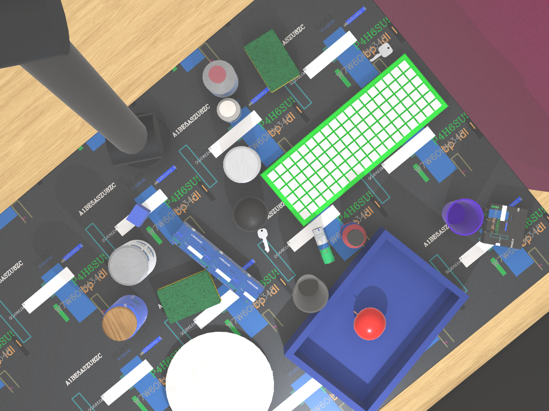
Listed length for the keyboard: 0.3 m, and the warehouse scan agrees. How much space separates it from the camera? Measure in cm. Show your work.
Actual size = 30.0 cm, as given
Edges: (282, 200), (426, 79)
Apparent size = sqrt((426 - 282)**2 + (200 - 79)**2) = 188 px
Focal length ~ 890 px
Depth = focal length * actual size / apparent size = 890 * 30.0 / 188 = 142.0 cm
